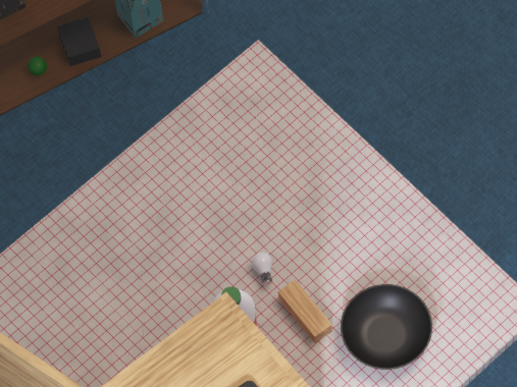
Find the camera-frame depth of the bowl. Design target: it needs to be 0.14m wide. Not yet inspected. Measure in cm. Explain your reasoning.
Actual size ≈ 14.6 cm
Opposite edges: (341, 326), (431, 326)
Apparent size = 431 - 341 = 90 px
Focal length ≈ 2460 px
Depth = focal length × actual size / apparent size = 2460 × 14.6 / 90 = 399.1 cm
